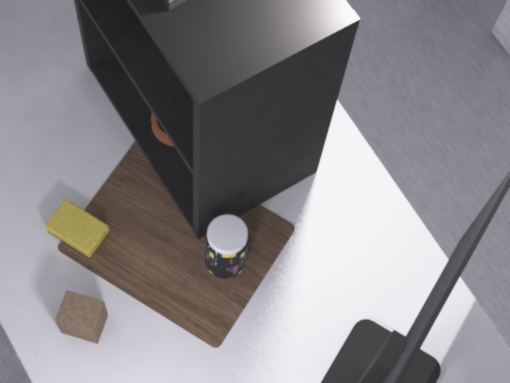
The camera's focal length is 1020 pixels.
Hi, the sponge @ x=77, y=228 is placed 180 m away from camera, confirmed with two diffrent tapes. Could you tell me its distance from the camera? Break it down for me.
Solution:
180 m can't be right, so I'll go by the picture.
Actual size: about 6.6 cm
Edge pixels: (67, 244), (87, 213)
Size in the image = sqrt((87 - 67)^2 + (244 - 213)^2) = 37 px
Distance from the camera = focal length * actual size / size in the image = 1020 * 6.6 / 37 = 181.9 cm
